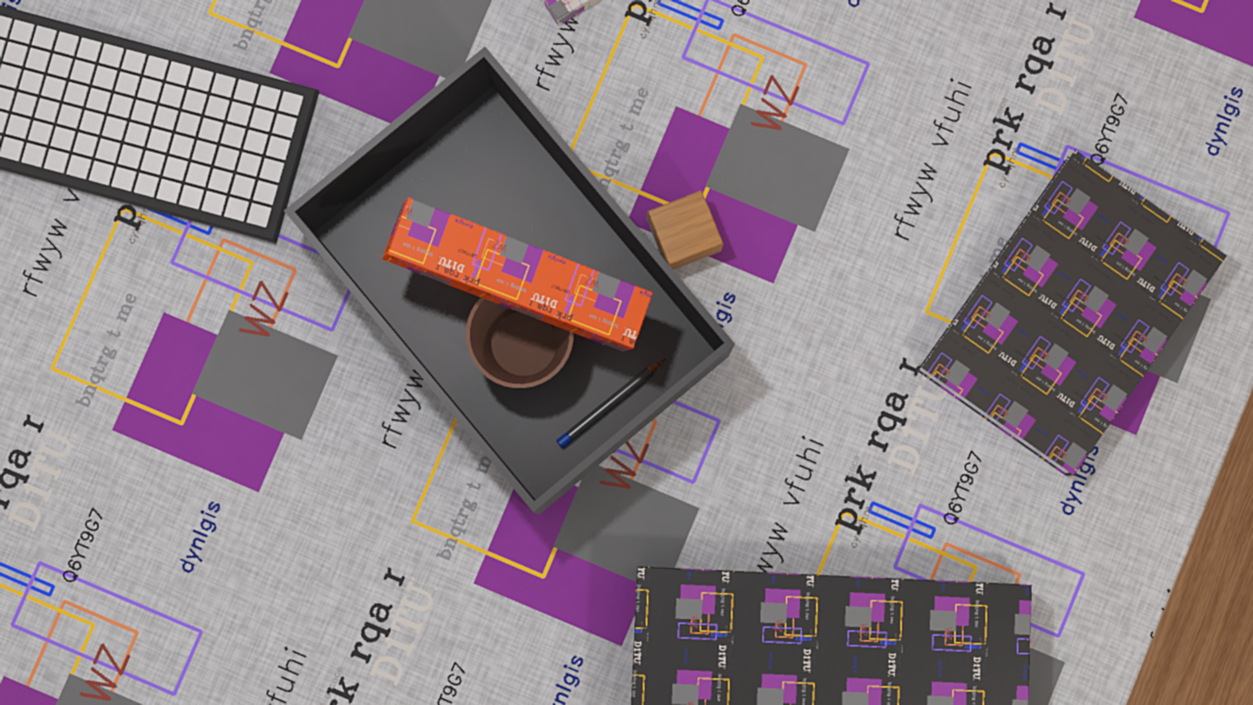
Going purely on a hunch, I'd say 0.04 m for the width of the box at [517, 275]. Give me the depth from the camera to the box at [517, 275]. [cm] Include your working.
Actual span ≈ 5.0 cm
Edges: (506, 306), (529, 244)
Span in the image = √((529 − 506)² + (306 − 244)²) = 66 px
Focal length ≈ 2370 px
Depth = focal length × actual span ÷ span in the image = 2370 × 5.0 ÷ 66 = 179.5 cm
